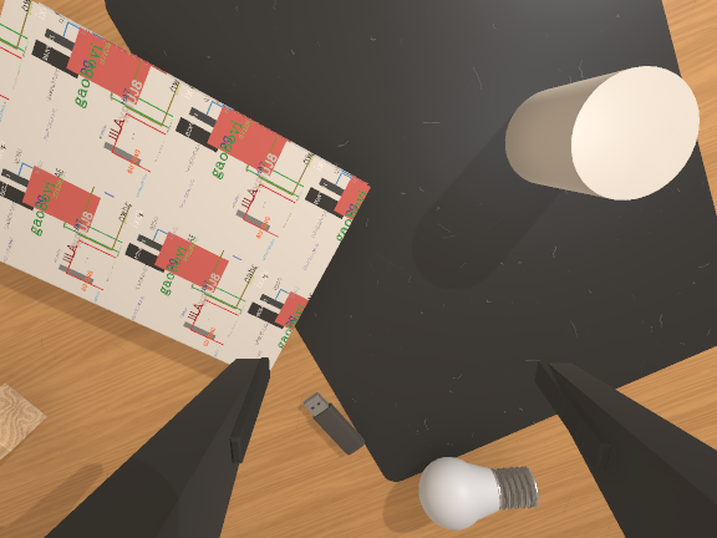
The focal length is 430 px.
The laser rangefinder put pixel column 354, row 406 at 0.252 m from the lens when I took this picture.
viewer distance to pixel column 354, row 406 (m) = 0.252
